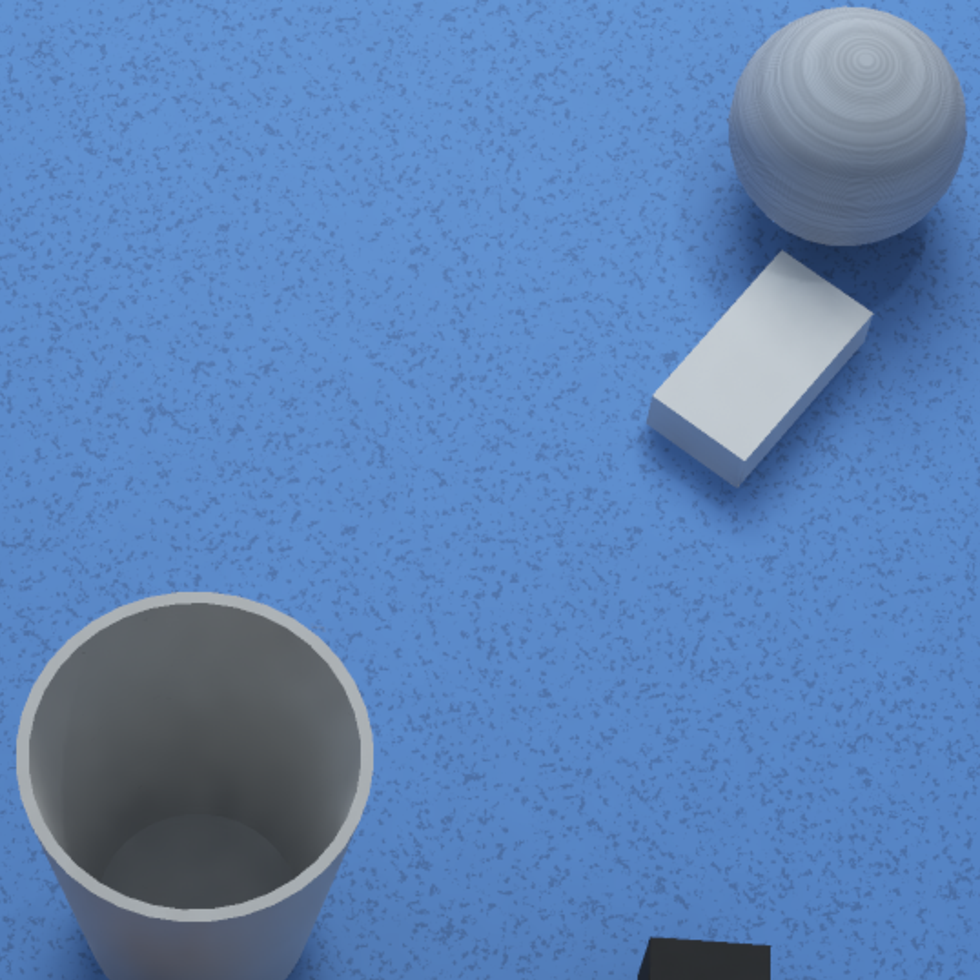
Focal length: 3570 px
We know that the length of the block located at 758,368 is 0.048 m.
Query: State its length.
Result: 0.048 m.
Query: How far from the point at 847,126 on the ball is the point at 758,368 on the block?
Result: 0.053 m.
